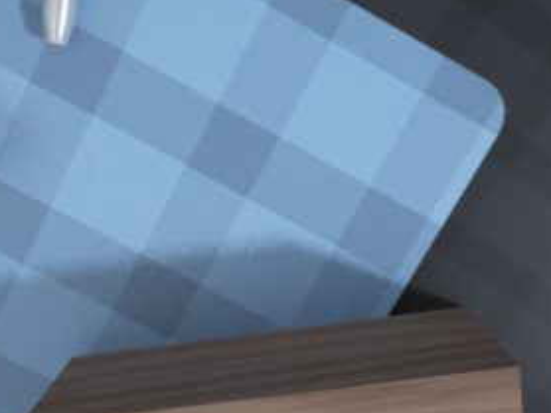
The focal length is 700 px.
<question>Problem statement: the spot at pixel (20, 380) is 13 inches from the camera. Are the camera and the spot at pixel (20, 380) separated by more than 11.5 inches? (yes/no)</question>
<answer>Yes</answer>
